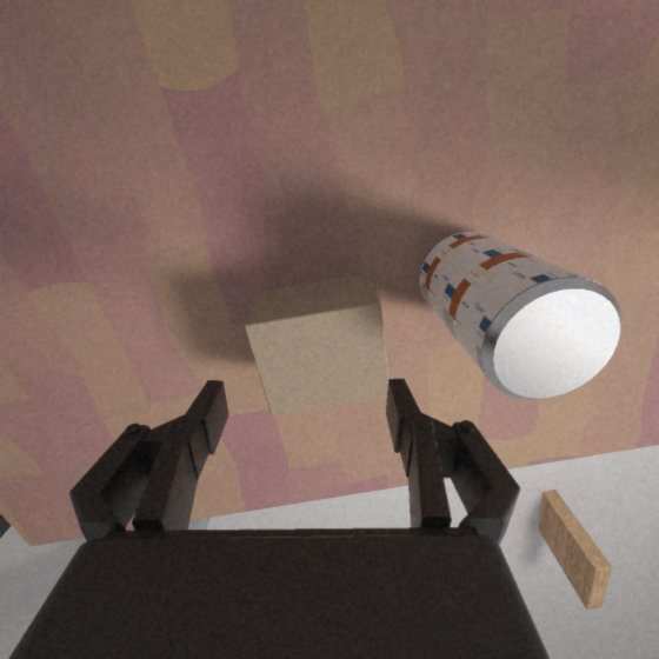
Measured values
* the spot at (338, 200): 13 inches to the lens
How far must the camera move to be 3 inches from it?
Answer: Going by the figure you gave, it's 10 inches.
